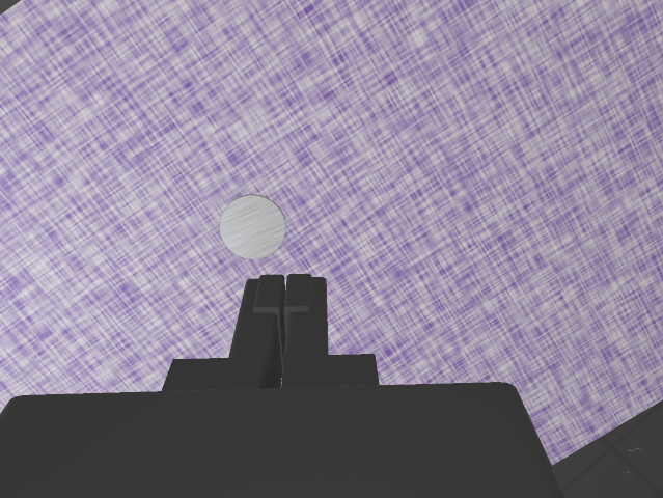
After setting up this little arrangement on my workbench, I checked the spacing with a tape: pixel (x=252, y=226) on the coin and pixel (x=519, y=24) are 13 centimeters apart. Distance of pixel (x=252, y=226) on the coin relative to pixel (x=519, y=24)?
13 centimeters.
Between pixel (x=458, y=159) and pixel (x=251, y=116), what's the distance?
About 8.4 centimeters.
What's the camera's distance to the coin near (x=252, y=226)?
About 19.8 centimeters.
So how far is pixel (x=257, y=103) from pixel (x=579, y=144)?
About 13.2 centimeters.
